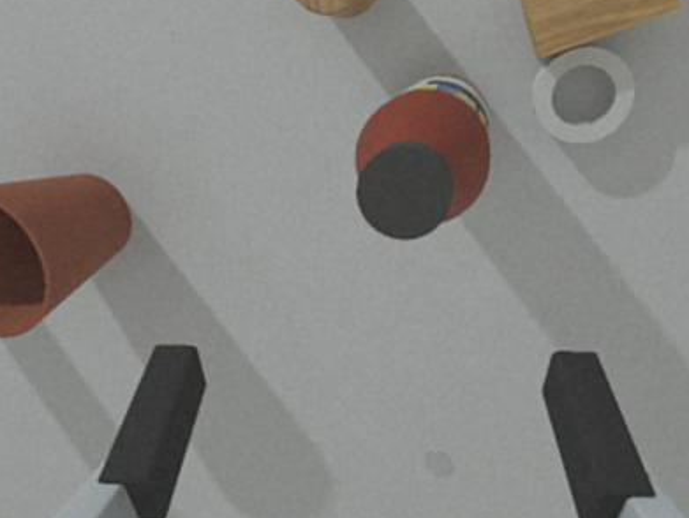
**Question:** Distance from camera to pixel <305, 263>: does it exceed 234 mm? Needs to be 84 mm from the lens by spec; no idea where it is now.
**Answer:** yes

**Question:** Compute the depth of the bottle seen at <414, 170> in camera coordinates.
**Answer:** approximately 171 mm

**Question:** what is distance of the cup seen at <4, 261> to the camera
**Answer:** approximately 379 mm

